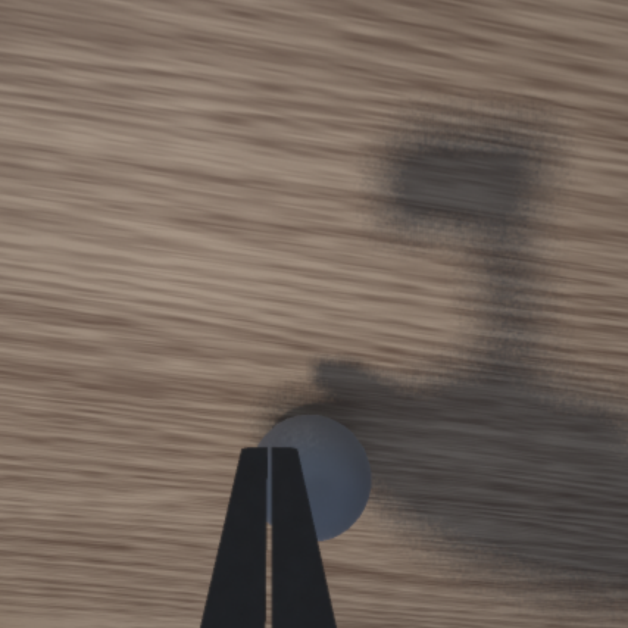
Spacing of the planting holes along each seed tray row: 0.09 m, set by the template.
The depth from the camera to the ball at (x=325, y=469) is 0.14 m.
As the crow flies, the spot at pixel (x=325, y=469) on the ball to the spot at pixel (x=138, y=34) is 0.14 m.
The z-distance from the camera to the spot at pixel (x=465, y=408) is 0.18 m.
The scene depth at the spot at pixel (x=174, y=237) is 0.14 m.
